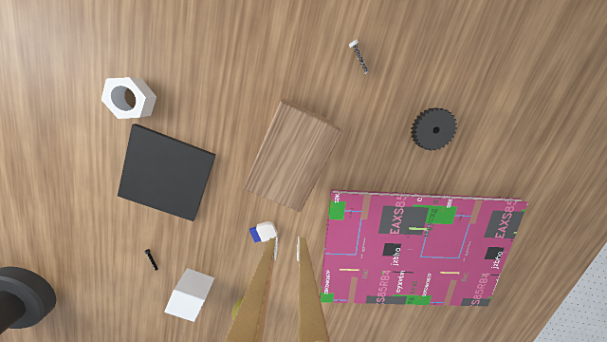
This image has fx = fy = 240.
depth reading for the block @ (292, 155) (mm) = 206
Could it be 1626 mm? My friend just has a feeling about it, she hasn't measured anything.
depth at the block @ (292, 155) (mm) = 206
